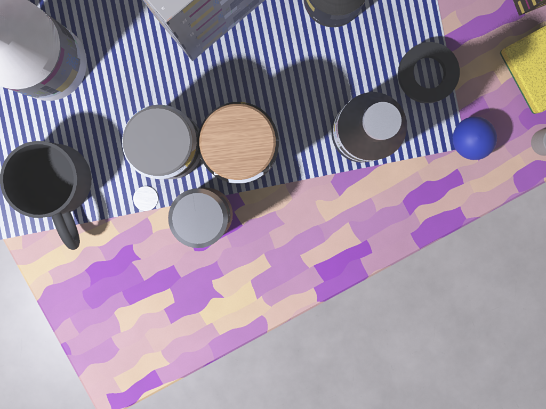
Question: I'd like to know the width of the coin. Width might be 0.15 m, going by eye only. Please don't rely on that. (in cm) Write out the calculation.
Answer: Distance ≈ 118.6 cm
Edges: (133, 198), (158, 198)
Apparent span = 158 - 133 = 25 px
Focal length ≈ 1190 px
Physical span = distance · apparent span / focal length = 118.6 · 25 / 1190 = 2.5 cm
